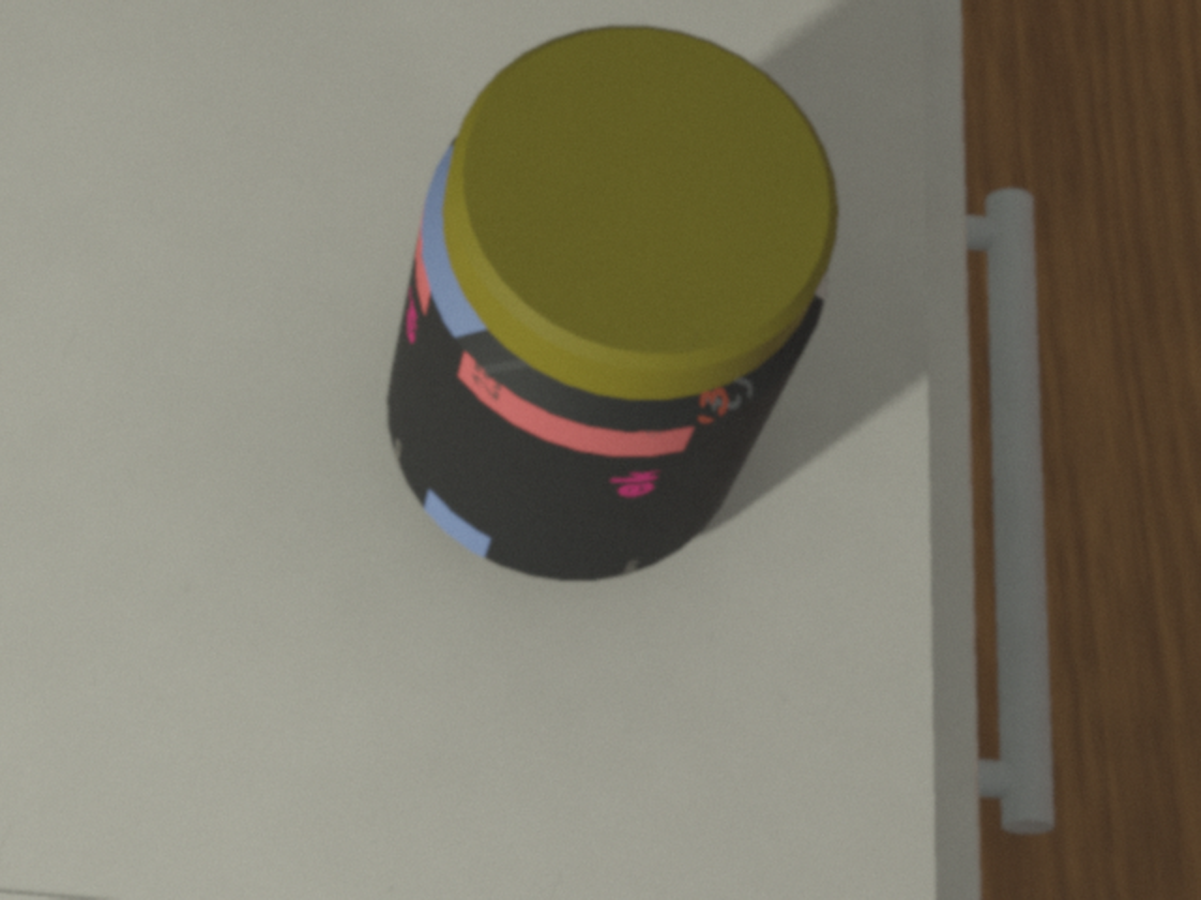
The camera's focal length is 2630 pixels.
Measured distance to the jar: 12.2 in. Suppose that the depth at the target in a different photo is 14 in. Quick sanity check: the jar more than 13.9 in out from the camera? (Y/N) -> N
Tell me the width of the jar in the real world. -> 2 in
